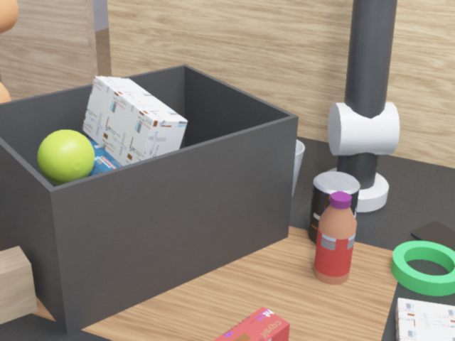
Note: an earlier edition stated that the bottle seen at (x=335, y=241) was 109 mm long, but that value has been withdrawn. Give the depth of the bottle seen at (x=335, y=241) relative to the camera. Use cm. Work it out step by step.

True size ≈ 14.4 cm
Edge pixels: (329, 283), (342, 191)
Apparent size = sqrt((342 - 329)^2 + (283 - 191)^2) = 93 px
Focal length ≈ 630 px
Depth = focal length * true size / apparent size = 630 * 14.4 / 93 = 97.5 cm
